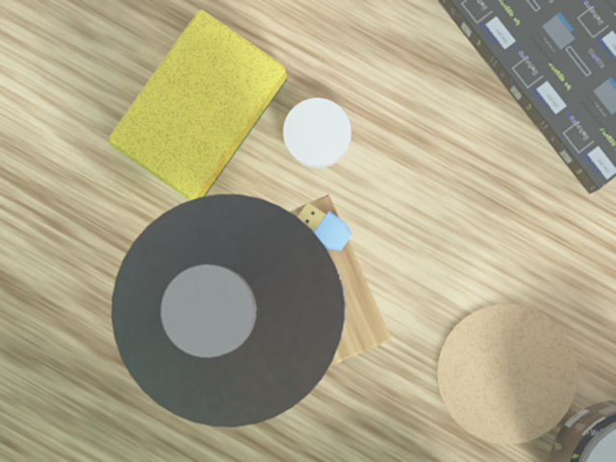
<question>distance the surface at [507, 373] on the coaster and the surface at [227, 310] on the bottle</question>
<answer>Straight-line distance, the surface at [507, 373] on the coaster to the surface at [227, 310] on the bottle: 503 millimetres.</answer>
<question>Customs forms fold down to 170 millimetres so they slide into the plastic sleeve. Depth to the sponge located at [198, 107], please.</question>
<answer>The camera is separated from the sponge located at [198, 107] by 937 millimetres.</answer>
